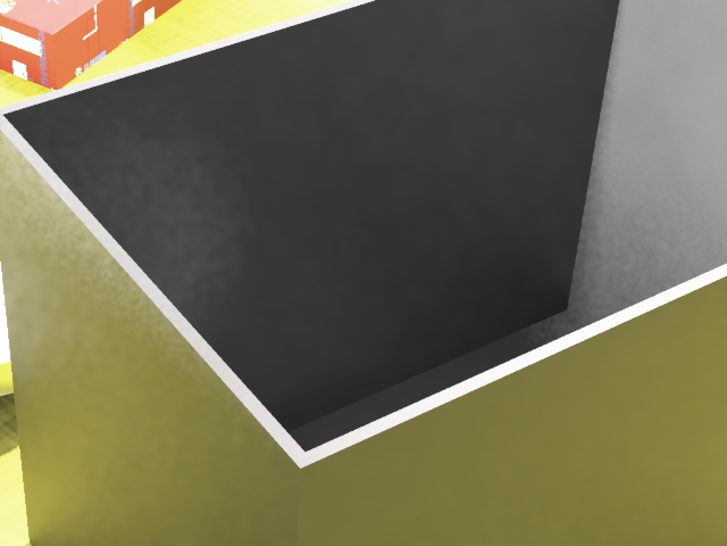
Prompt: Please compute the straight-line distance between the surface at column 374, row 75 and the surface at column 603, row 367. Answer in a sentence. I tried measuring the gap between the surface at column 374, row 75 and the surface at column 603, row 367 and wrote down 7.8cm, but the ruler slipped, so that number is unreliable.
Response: Measured in 3D, the distance from the surface at column 374, row 75 to the surface at column 603, row 367 is 20.3cm.

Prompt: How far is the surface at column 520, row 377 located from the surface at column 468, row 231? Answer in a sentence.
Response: The distance from the surface at column 520, row 377 to the surface at column 468, row 231 is 27.9cm.

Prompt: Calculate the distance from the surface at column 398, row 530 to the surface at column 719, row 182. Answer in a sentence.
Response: Between the surface at column 398, row 530 and the surface at column 719, row 182, the distance is 28.8cm.

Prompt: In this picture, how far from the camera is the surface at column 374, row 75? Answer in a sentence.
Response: The camera is separated from the surface at column 374, row 75 by 68.7cm.

